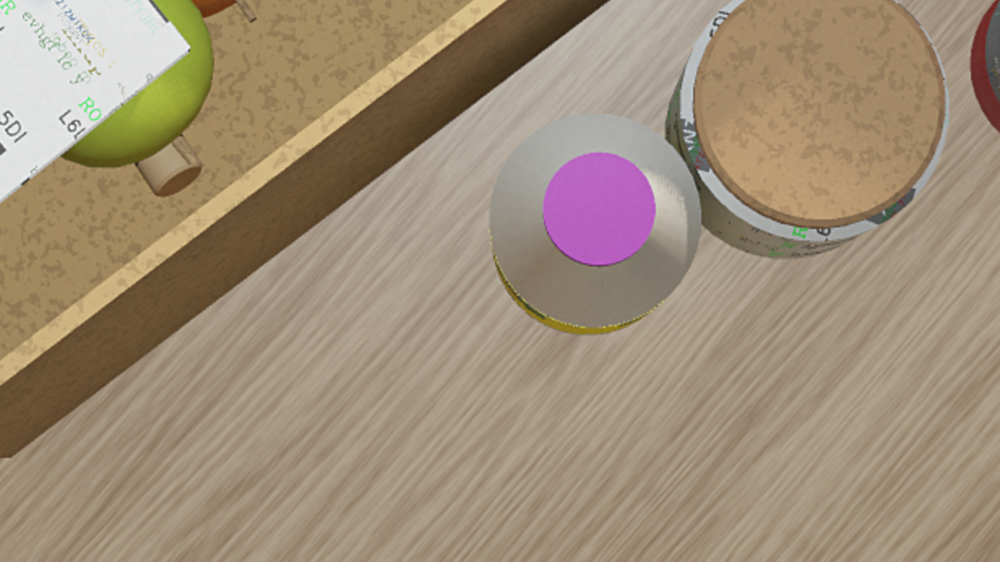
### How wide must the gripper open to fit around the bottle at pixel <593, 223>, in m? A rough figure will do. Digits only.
0.06

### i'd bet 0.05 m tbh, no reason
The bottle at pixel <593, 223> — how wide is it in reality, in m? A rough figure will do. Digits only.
0.06

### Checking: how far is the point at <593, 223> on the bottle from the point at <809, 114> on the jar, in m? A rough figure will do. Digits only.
0.07

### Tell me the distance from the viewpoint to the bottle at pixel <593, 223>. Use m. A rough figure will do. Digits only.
1

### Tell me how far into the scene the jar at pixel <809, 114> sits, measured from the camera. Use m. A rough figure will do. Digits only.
1.04

